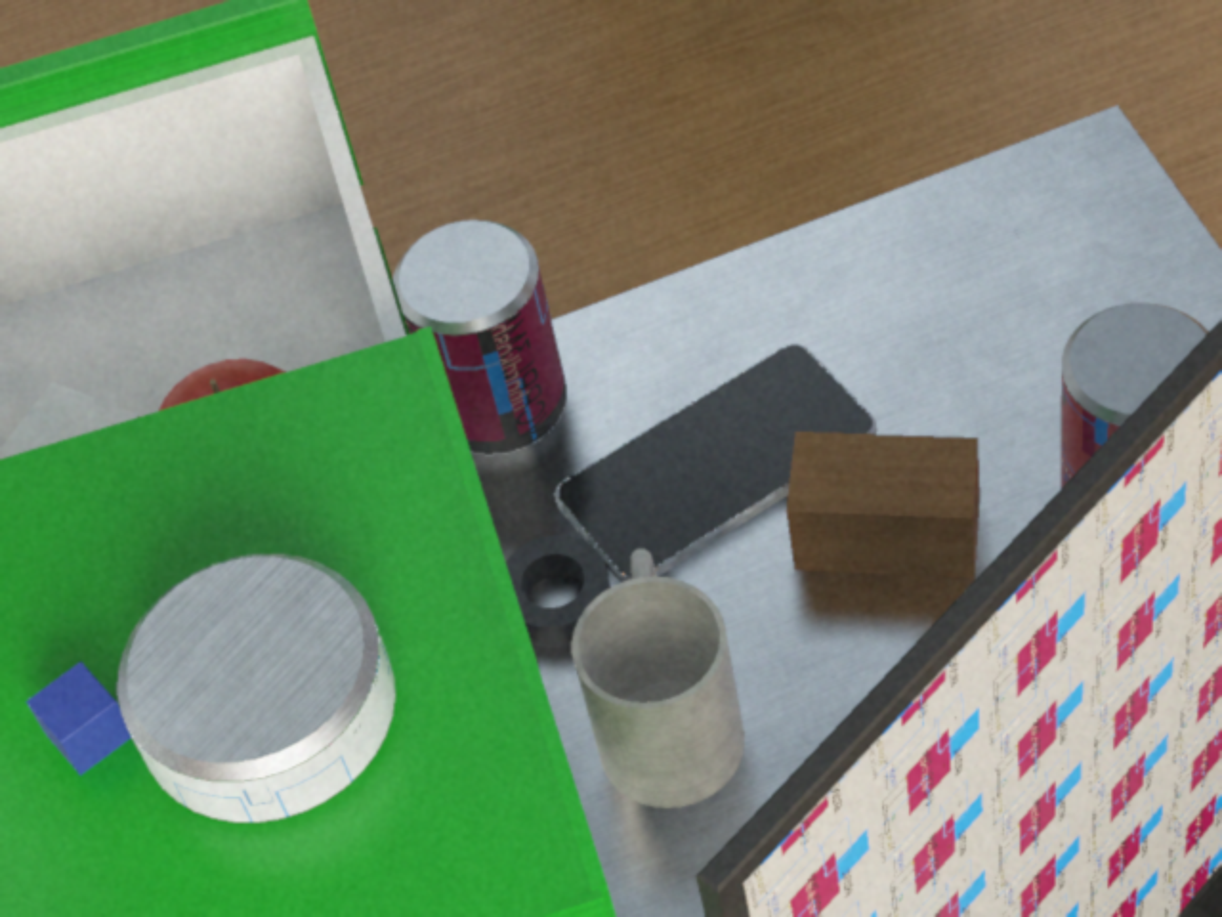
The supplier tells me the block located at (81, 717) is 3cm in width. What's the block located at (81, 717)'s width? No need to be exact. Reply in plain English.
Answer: 3cm wide.
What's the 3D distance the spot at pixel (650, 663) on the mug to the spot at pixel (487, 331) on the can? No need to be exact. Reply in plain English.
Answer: Straight line: 24cm.
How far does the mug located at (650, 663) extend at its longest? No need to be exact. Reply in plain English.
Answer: 15cm.
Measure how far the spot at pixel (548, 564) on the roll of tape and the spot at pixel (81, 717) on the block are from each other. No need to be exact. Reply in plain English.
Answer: I get 66cm.
